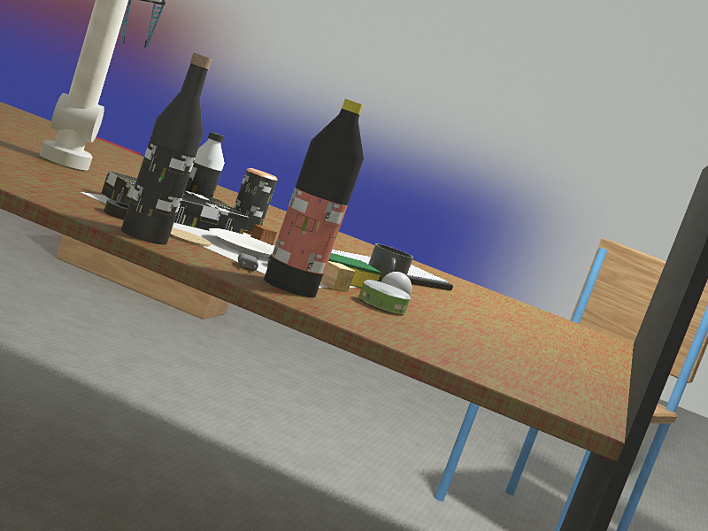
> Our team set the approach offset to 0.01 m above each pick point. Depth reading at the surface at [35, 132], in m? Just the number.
2.55
